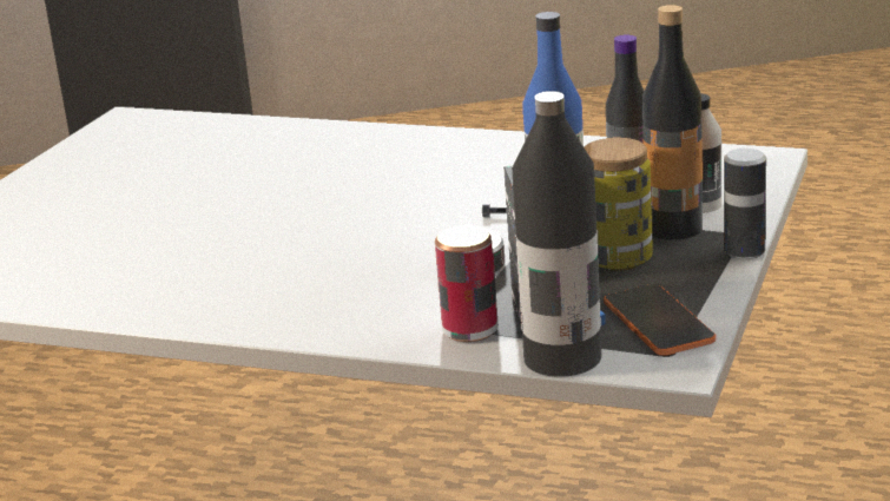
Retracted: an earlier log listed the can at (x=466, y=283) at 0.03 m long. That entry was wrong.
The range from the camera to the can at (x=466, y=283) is 1.75 m.
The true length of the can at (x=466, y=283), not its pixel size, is 0.13 m.
